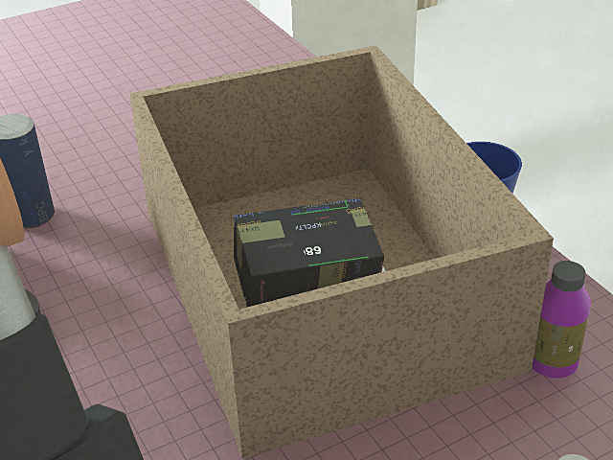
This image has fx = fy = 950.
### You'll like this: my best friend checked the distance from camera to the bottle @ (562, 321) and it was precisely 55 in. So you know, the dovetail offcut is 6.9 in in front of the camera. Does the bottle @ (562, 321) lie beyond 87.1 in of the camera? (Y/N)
N

